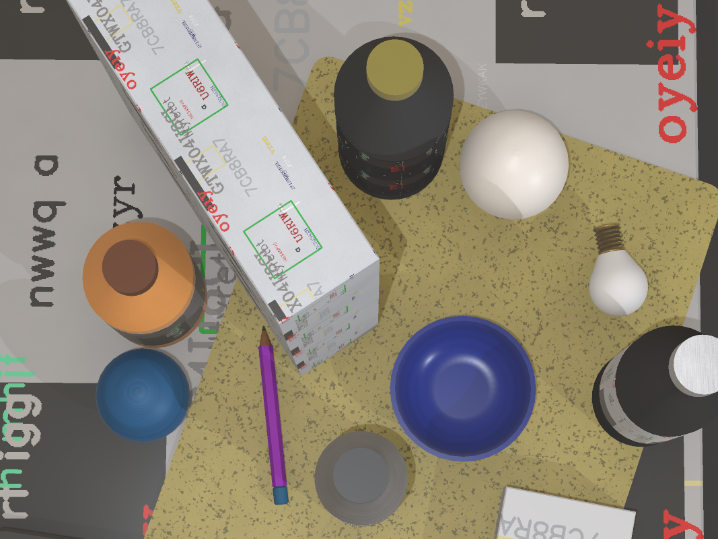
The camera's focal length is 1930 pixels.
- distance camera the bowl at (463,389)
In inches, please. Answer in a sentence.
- It's 46.9 inches away.
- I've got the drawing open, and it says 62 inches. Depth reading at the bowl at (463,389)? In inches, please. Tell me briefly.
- Depth: 62 inches.
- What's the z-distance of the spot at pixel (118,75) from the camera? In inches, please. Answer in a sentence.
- That's 48.2 inches.
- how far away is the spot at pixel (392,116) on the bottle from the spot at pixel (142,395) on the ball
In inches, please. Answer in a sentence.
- It comes to 12.3 inches.
